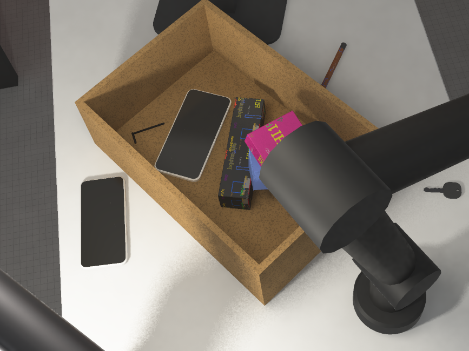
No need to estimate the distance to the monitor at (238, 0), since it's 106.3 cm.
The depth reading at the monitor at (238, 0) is 106.3 cm.
